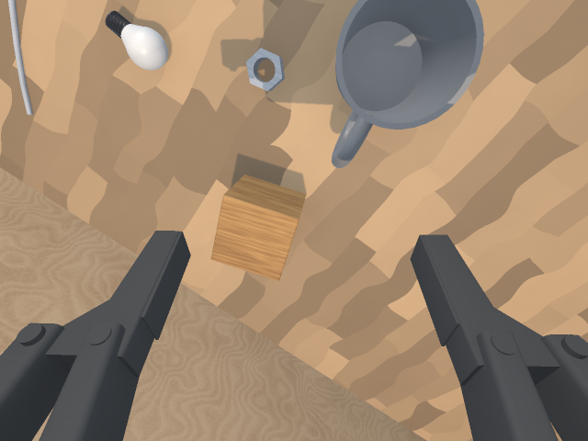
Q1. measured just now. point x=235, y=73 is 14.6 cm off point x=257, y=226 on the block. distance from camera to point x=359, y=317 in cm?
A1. Depth: 37.5 cm.

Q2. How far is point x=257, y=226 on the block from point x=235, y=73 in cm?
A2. No need to estimate: it's 14.6 cm.

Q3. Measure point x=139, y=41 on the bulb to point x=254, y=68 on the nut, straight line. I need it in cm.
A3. 9.7 cm

